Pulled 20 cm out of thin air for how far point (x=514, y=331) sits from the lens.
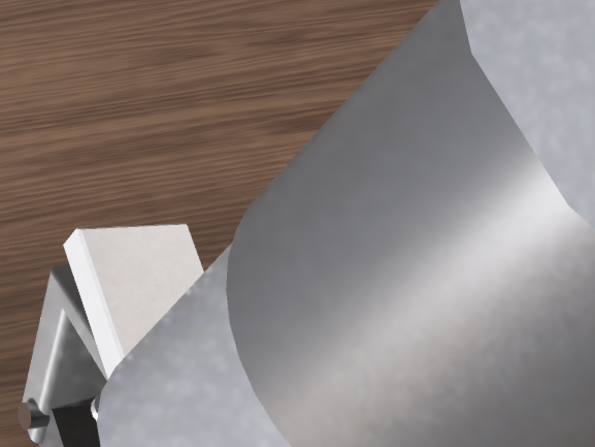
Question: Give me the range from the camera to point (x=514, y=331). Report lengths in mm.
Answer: 190 mm

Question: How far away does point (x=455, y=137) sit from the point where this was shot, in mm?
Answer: 187 mm

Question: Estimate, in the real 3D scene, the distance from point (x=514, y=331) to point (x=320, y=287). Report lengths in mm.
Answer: 26 mm

